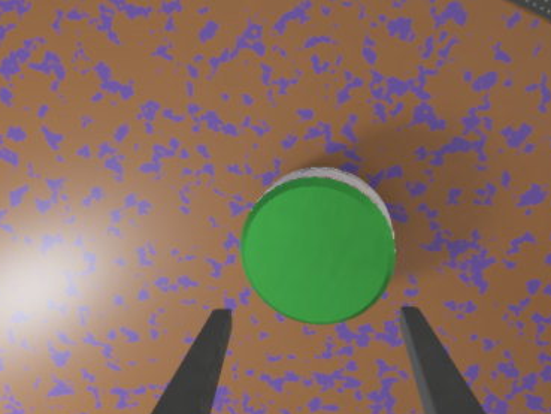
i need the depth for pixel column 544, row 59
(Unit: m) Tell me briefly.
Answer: Roughly 0.213 m.
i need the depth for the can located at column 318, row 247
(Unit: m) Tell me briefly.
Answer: Around 0.233 m.
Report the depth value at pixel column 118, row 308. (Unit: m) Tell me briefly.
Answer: Maybe 0.314 m.
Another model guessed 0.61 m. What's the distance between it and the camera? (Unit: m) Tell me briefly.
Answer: Close to 0.314 m.
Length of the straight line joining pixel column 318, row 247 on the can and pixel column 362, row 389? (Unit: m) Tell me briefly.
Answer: About 0.119 m, straight-line.
